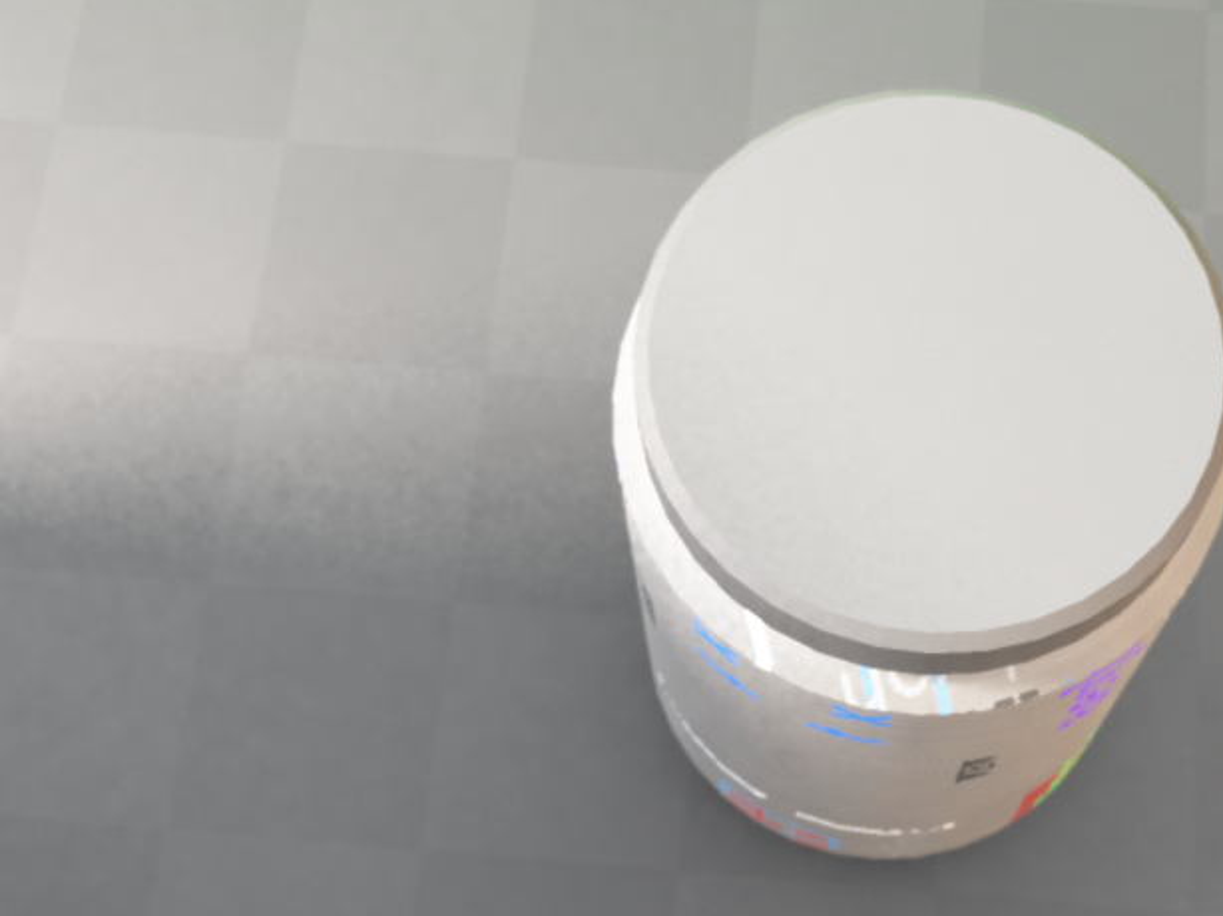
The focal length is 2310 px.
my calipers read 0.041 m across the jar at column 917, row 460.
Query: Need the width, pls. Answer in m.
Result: 0.041
